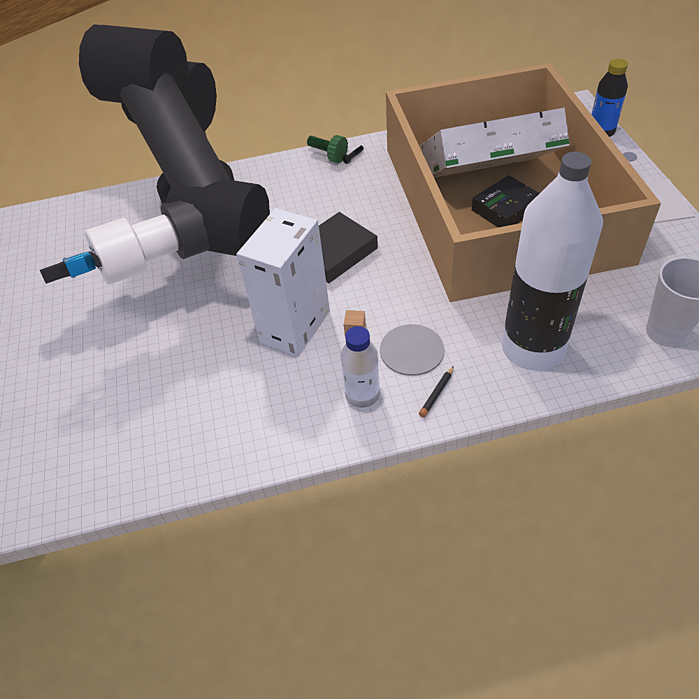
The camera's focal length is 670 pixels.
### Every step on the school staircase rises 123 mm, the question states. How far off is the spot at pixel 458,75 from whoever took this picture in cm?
289.6

